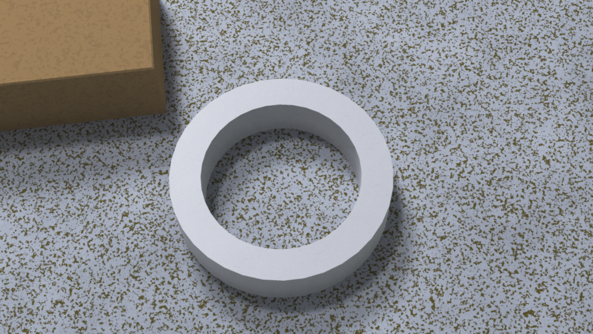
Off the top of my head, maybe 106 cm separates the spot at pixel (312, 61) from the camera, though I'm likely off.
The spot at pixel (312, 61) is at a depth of 49 cm.
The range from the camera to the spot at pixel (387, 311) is 42 cm.
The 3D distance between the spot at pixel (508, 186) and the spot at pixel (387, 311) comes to 9 cm.
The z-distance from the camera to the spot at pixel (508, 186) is 45 cm.
